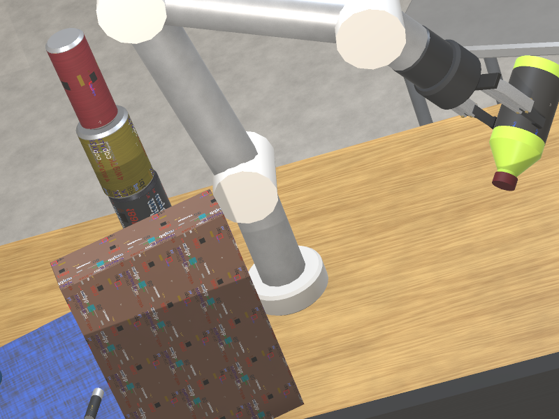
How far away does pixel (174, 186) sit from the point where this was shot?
435cm

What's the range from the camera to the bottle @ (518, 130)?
233cm

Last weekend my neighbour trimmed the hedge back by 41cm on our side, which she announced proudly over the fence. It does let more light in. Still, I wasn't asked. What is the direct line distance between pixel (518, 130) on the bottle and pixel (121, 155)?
53cm

